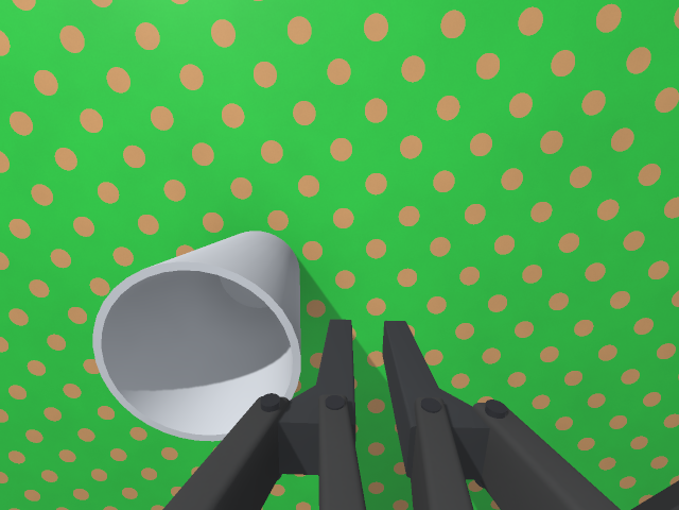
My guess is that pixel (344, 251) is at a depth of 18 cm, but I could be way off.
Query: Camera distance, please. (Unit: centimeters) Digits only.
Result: 21
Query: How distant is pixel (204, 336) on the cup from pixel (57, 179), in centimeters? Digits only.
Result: 13
